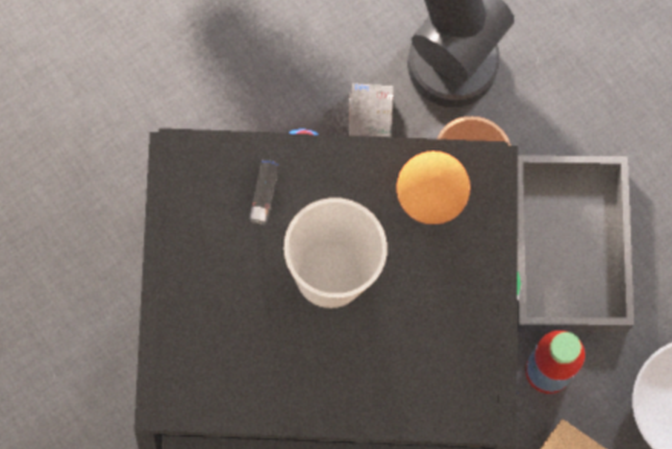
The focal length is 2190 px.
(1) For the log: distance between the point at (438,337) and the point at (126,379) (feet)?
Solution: 2.4 feet
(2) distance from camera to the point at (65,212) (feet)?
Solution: 7.9 feet
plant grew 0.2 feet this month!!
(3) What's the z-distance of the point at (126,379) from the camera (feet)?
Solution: 7.8 feet
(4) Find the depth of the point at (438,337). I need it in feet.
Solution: 5.7 feet
